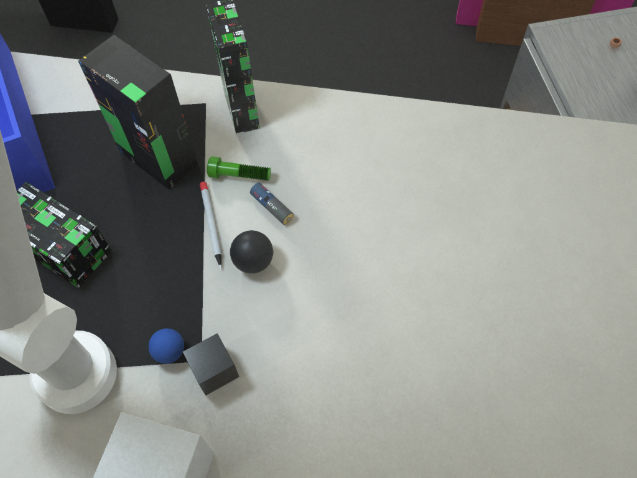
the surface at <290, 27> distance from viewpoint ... 92.4 inches
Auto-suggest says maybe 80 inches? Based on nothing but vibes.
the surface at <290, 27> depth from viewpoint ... 92.4 inches
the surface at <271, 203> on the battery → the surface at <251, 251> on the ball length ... 3.9 inches
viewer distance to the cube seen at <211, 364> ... 30.5 inches
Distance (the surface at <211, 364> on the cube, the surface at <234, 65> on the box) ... 15.4 inches
